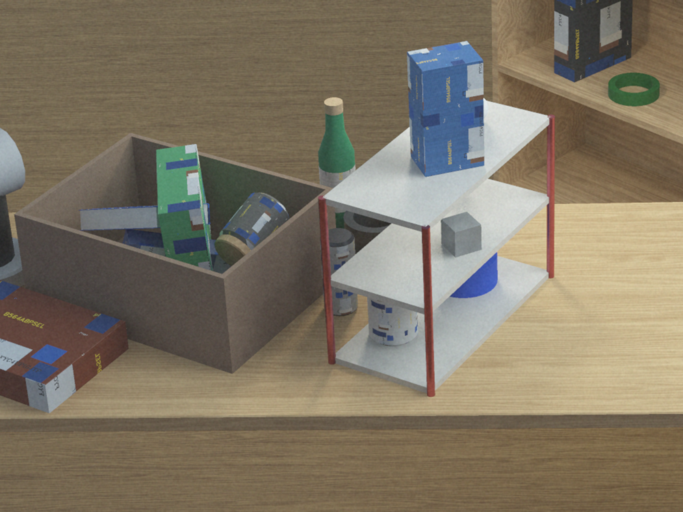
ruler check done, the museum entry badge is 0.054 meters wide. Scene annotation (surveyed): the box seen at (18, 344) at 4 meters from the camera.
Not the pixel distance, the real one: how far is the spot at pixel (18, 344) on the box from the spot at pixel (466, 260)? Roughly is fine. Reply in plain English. It comes to 0.9 meters.
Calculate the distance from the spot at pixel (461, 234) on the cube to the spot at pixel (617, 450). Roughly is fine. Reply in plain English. I get 1.7 meters.
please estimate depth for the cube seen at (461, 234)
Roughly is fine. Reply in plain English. The depth is 3.9 meters.
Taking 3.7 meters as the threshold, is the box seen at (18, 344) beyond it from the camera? yes
